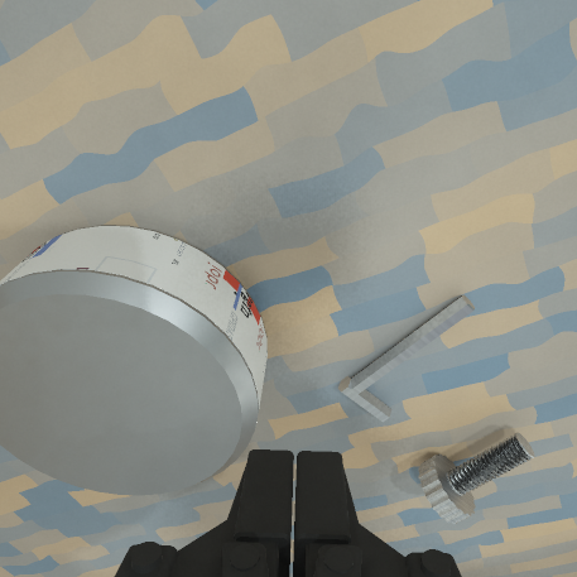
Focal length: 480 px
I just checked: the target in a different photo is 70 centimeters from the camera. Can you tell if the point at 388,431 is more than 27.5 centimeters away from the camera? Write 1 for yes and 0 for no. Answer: 0
